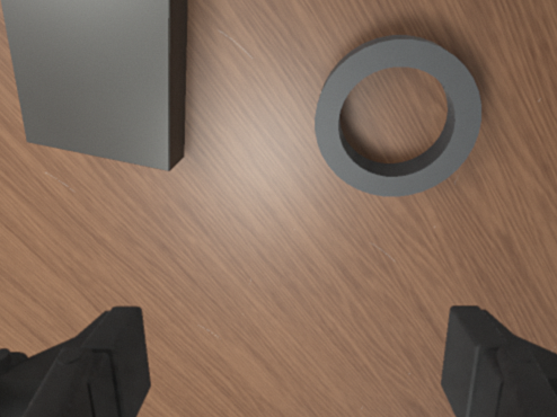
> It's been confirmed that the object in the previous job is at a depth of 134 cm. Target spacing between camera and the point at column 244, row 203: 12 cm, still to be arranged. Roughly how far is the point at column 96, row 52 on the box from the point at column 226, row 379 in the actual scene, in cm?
36
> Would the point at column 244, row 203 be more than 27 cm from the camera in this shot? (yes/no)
yes
